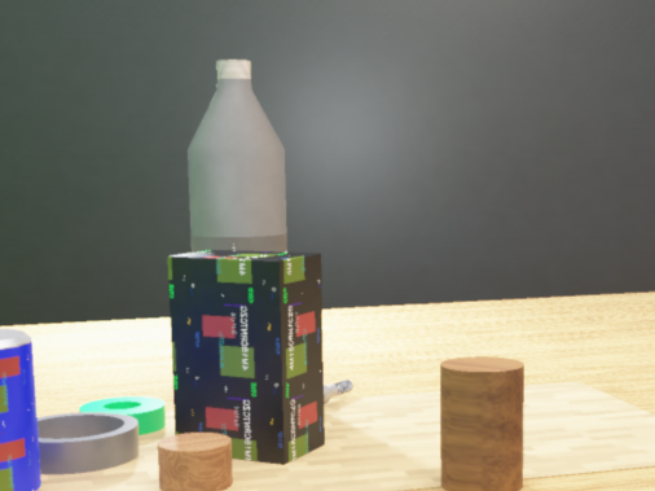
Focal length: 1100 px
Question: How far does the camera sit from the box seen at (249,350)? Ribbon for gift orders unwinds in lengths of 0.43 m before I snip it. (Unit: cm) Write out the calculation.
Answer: True size ≈ 11.4 cm
Opposite edges: (172, 359), (323, 356)
Size in pixels = √((323 - 172)² + (359 - 356)²) = 151 px
Depth = focal length · true size / size in pixels = 1100 · 11.4 / 151 = 83.0 cm
